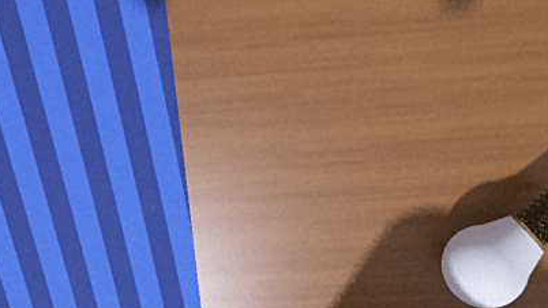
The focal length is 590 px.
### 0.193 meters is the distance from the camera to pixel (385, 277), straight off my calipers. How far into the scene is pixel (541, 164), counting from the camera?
0.184 meters

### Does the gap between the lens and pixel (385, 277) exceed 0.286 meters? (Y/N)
N

